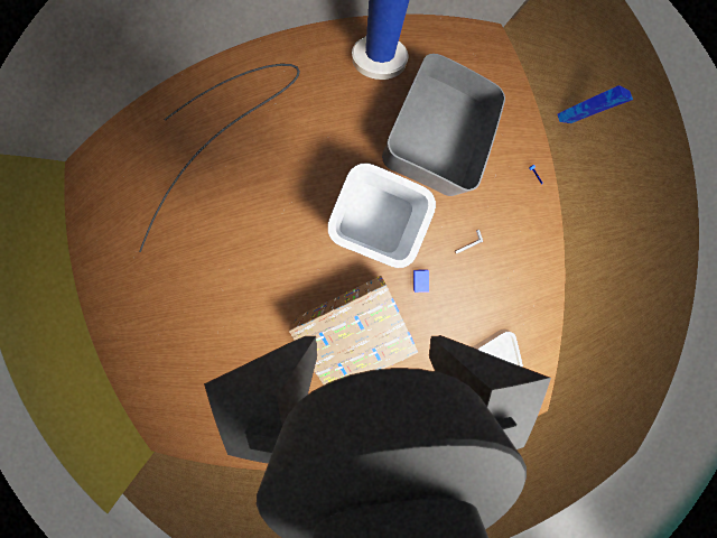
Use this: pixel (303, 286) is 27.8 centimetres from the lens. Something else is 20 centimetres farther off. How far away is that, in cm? It works out to 47.8 centimetres.
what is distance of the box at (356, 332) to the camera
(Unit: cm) 24.1 centimetres.
